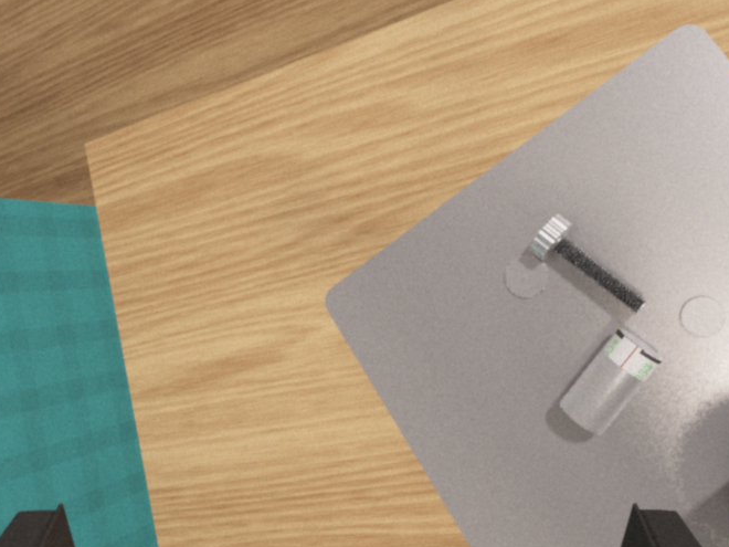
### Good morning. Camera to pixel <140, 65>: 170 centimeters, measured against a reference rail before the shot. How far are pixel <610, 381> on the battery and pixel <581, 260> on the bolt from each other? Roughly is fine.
8 centimeters

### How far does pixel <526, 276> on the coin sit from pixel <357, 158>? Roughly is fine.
16 centimeters

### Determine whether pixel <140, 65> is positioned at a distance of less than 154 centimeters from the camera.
No

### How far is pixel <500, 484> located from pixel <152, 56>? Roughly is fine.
148 centimeters

